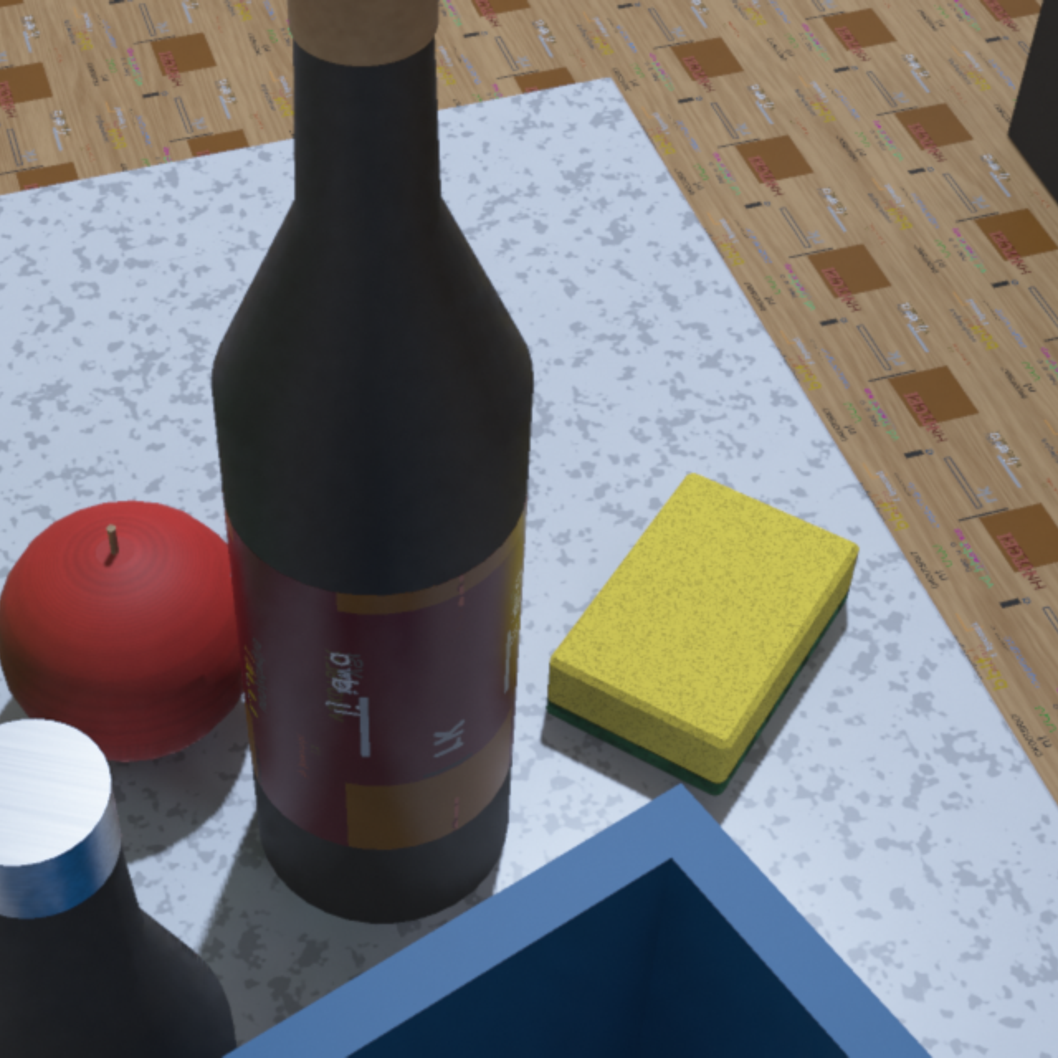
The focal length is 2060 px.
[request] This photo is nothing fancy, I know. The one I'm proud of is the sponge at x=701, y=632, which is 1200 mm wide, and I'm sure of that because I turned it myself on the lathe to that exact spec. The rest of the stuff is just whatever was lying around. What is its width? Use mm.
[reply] I think there's been a mix-up: it looks like 65 mm, not 1200 mm.
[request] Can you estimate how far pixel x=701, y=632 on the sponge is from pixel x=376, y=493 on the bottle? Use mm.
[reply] ~205 mm.
